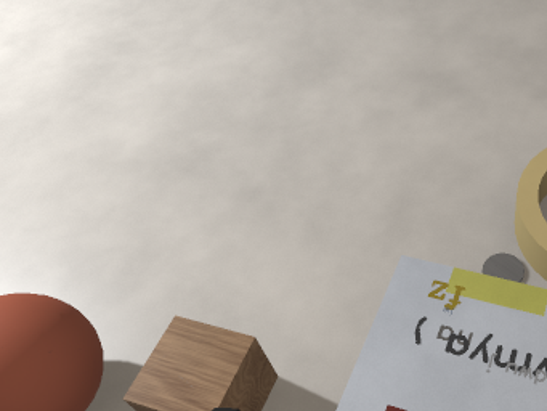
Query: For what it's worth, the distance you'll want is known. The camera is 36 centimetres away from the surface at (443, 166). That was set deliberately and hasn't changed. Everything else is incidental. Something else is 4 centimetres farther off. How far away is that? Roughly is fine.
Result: 40 centimetres
